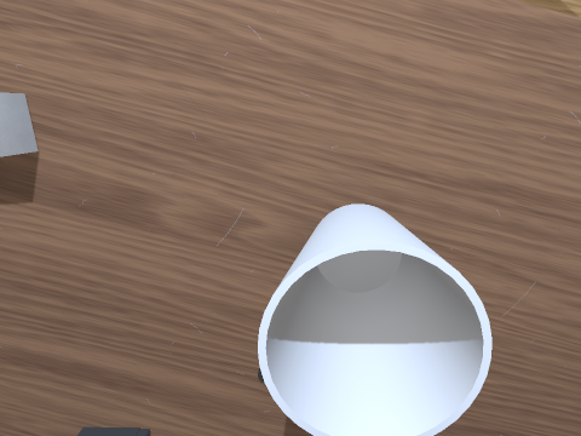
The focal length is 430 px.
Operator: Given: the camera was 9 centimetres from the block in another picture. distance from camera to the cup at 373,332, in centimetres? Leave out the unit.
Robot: 22.5
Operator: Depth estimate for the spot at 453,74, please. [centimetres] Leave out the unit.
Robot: 23.2
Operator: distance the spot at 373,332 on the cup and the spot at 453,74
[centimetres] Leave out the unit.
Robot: 14.6
